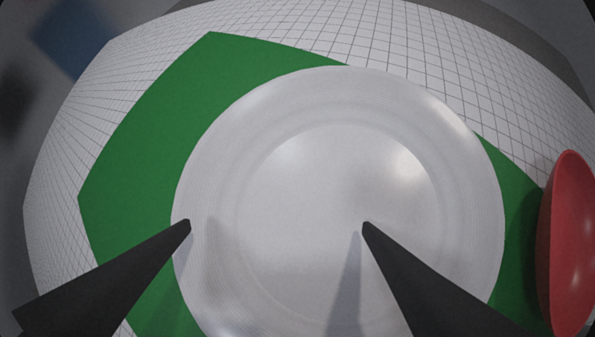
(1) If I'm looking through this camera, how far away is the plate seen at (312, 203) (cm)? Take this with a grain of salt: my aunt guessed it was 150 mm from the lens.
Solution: 11.7cm
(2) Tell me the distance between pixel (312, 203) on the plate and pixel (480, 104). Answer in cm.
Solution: 17.2cm
